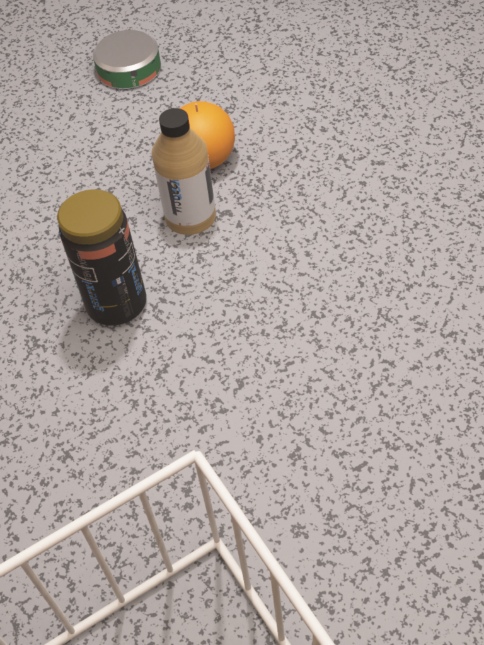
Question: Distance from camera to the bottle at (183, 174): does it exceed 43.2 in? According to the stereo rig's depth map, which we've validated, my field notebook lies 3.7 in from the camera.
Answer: Nope

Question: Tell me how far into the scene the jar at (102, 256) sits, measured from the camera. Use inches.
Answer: Roughly 33.2 in

